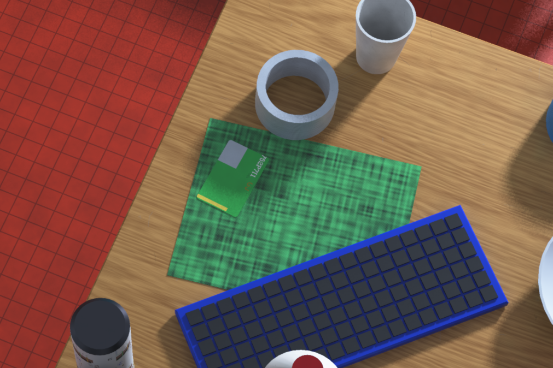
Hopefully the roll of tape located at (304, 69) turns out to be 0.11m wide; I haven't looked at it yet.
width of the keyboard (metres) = 0.13
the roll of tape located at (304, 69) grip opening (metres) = 0.09
